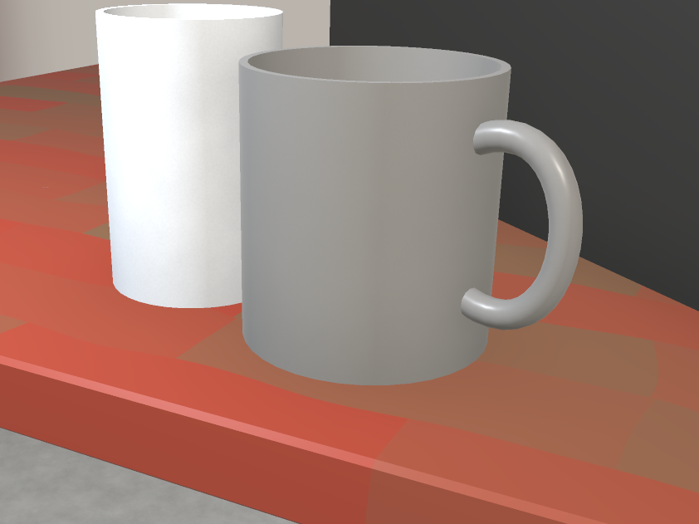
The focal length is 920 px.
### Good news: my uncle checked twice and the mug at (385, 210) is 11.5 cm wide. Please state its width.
11.5 cm

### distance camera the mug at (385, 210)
28.8 cm

